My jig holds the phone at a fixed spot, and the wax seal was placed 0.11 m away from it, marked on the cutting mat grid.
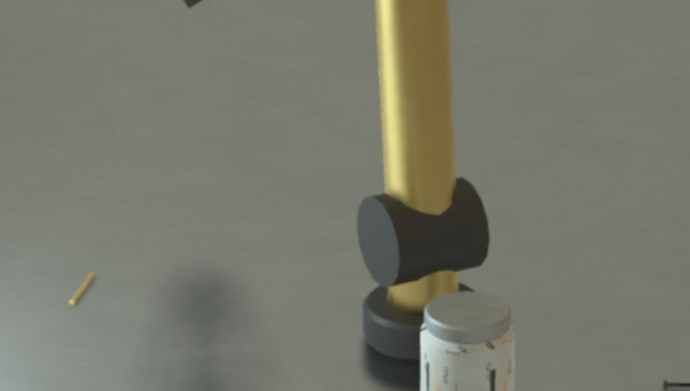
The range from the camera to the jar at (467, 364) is 2.11 m.
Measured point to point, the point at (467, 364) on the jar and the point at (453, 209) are 0.18 m apart.
